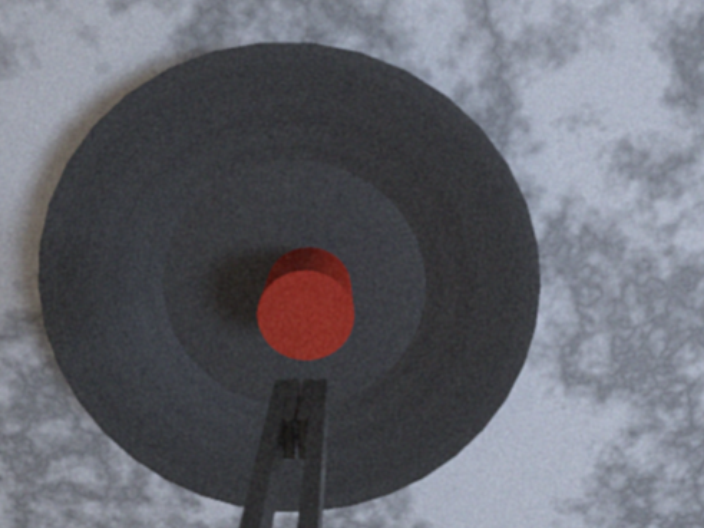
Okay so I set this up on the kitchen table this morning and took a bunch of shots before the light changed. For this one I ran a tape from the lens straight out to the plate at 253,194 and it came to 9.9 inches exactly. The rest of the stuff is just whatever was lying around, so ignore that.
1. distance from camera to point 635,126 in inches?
It's 10 inches away.
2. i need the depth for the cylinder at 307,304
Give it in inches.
The camera is 9.1 inches from the cylinder at 307,304.
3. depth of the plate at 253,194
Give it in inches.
Using the given value, 9.9 inches.
